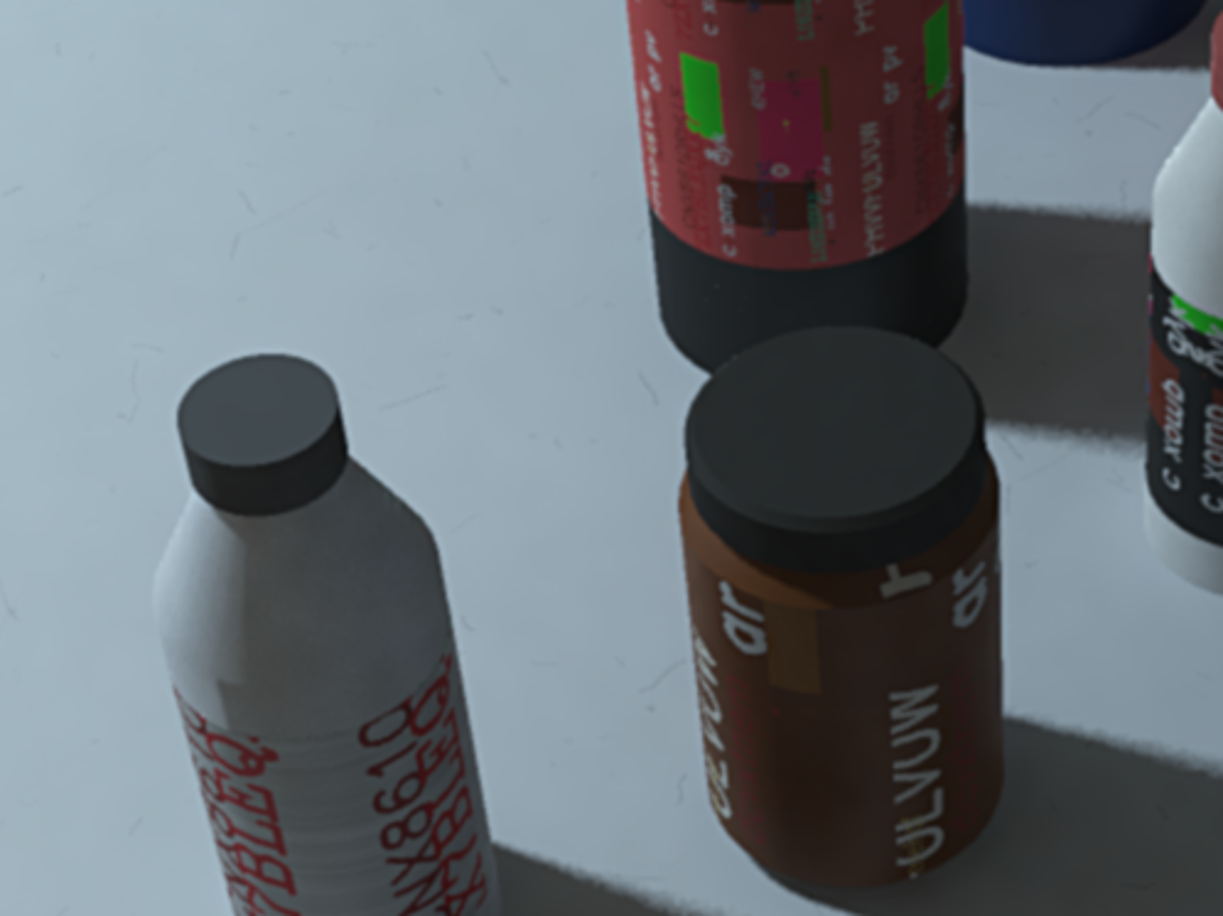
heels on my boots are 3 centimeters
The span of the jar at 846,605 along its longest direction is 12 centimeters.
